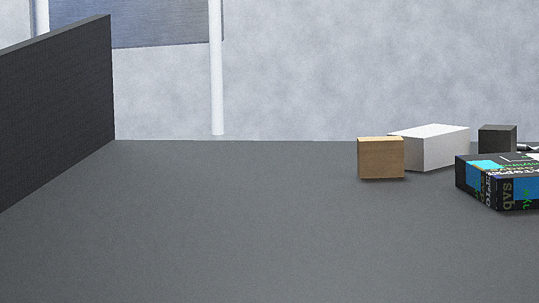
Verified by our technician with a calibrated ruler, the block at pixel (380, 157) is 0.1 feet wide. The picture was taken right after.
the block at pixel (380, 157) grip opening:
0.1 feet
